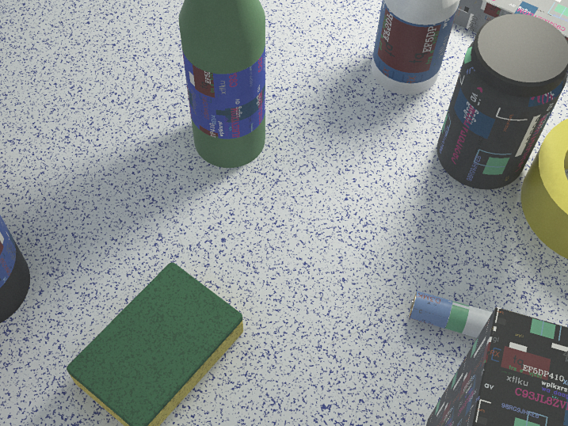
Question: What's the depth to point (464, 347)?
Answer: 57.9 centimetres

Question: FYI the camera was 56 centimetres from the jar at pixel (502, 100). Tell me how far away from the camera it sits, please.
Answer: 56 centimetres

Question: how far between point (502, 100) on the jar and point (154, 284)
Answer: 27.9 centimetres

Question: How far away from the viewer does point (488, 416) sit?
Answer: 36.3 centimetres

